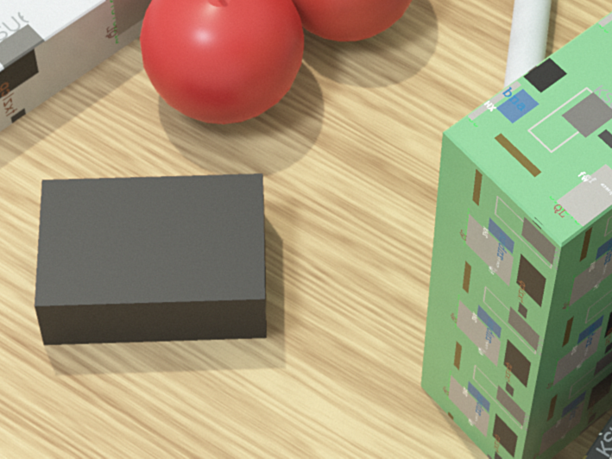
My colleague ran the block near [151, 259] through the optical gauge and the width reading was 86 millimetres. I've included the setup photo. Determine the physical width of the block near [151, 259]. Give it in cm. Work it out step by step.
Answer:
Real size ≈ 8.6 cm (given)
There's nothing to calculate: the width is 8.6 cm.
